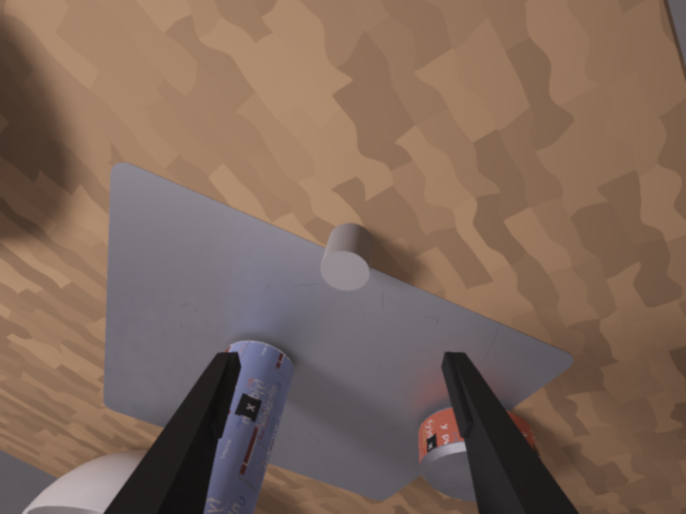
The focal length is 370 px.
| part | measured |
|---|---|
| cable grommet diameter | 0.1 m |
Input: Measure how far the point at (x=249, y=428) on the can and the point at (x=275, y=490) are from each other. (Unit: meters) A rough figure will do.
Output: 0.26 m
